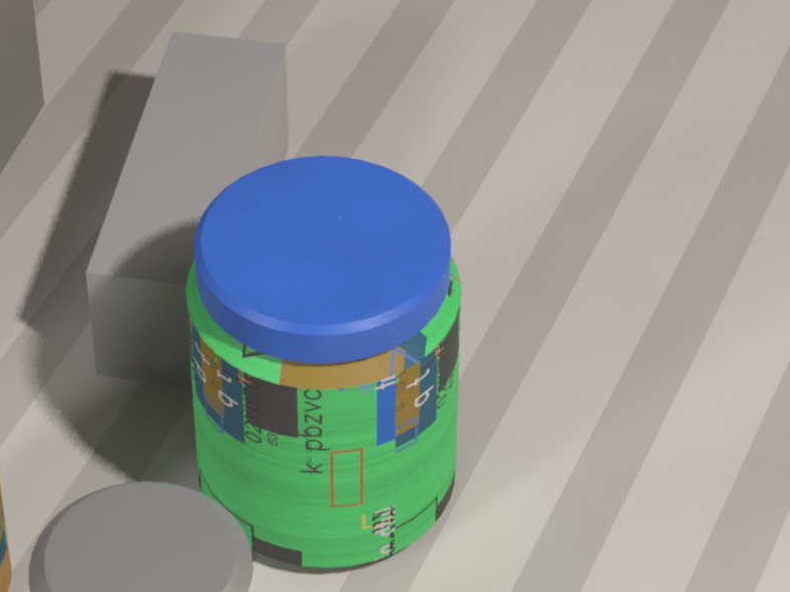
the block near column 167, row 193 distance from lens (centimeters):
86.1
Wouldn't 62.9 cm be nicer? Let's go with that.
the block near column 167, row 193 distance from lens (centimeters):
86.1
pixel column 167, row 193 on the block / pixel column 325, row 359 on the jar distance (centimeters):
13.3
